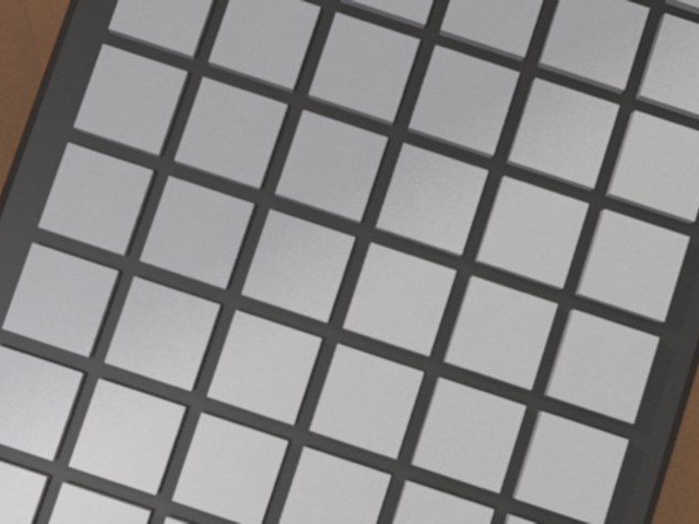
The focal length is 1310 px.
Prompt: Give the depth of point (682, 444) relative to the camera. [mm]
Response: about 251 mm

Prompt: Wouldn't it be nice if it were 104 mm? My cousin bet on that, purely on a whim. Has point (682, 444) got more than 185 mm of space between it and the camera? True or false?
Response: true

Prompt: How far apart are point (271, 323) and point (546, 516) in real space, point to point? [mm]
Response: about 60 mm

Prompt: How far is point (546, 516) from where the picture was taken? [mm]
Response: about 234 mm

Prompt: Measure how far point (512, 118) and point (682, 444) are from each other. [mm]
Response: about 70 mm

